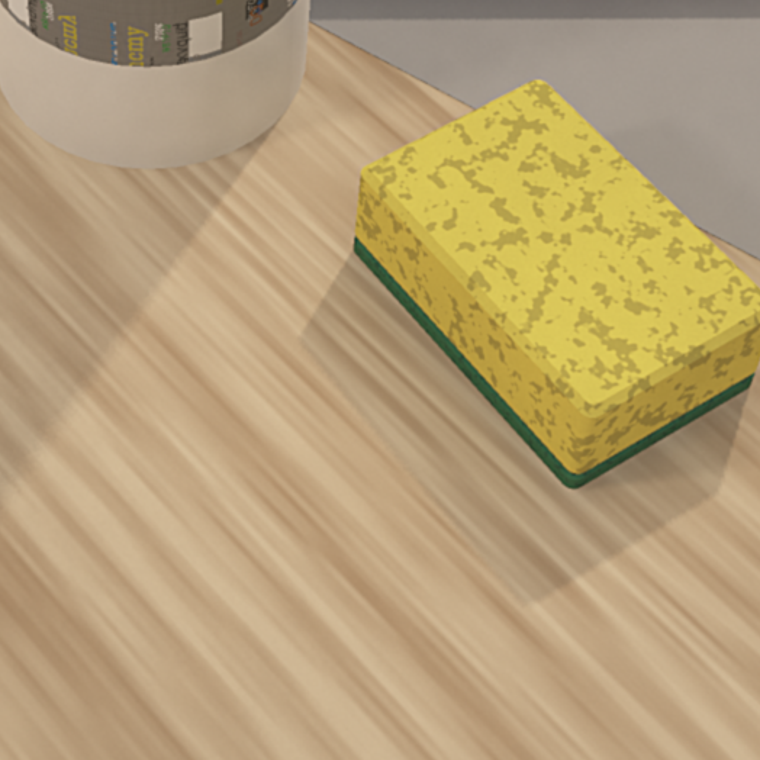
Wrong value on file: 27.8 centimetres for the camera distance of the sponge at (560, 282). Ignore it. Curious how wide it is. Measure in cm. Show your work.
Depth: about 54.0 cm
Edges: (457, 367), (655, 188)
Span in pixels = sqrt((655 - 457)^2 + (367 - 188)^2) = 267 px
Focal length: about 2190 px
Real span = depth * span in pixels / focal length = 54.0 * 267 / 2190 = 6.6 cm
